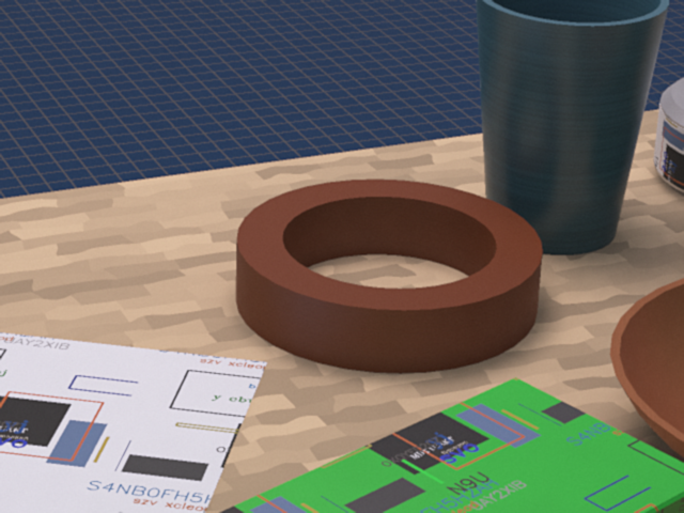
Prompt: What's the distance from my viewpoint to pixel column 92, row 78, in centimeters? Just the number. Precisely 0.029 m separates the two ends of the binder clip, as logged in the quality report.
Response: 290.2

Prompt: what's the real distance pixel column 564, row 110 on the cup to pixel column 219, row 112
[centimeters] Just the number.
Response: 207.2

